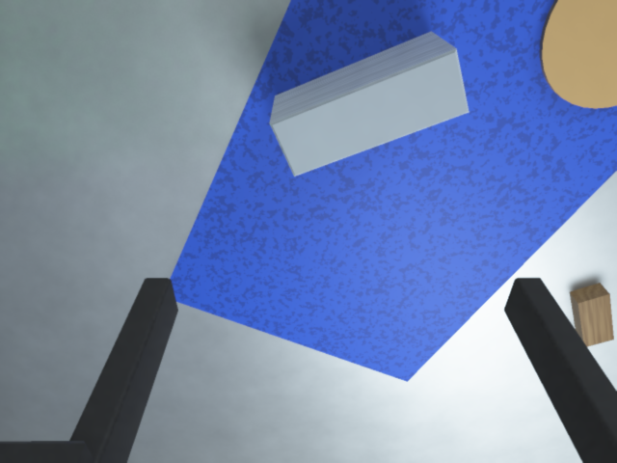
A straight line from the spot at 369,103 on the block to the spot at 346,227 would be 13 centimetres long.
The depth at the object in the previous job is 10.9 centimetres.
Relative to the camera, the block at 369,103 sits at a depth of 23.9 centimetres.
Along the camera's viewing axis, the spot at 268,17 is 26.6 centimetres out.
